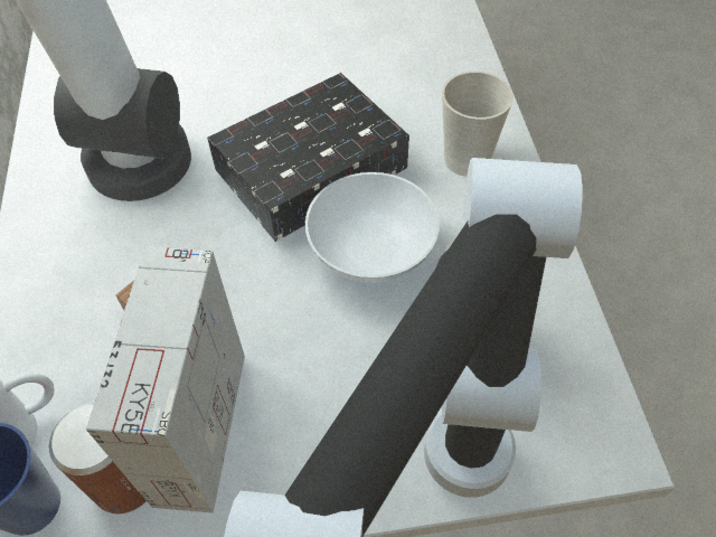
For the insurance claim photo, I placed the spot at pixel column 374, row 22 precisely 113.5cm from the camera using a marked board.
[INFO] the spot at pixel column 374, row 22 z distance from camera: 113.5cm
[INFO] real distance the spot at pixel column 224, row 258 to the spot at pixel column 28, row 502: 35.1cm
